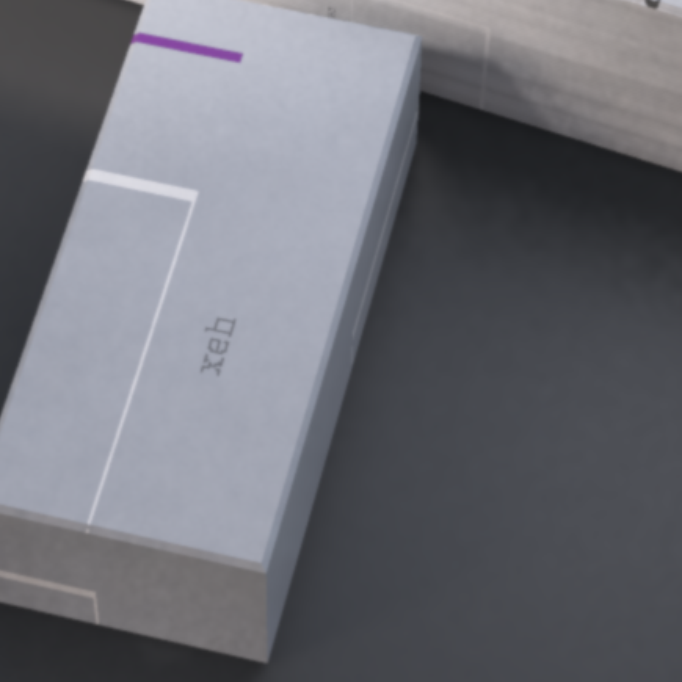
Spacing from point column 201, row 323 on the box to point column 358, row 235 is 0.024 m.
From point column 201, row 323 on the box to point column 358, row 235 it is 0.024 m.
